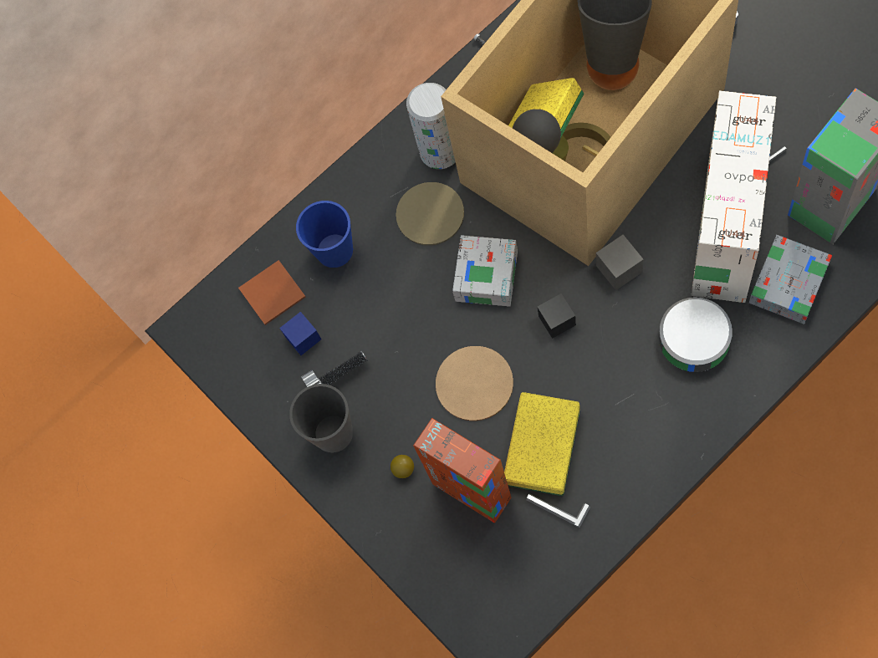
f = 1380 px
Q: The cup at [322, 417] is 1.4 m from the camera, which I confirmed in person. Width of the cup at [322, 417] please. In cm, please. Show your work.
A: Distance from the camera = 140.0 cm (as stated)
Edge pixels: (295, 396), (352, 434)
Size in pixels = sqrt((352 - 295)**2 + (434 - 396)**2) = 69 px
Real size = distance from the camera * size in pixels / focal length = 140.0 * 69 / 1380 = 7.0 cm
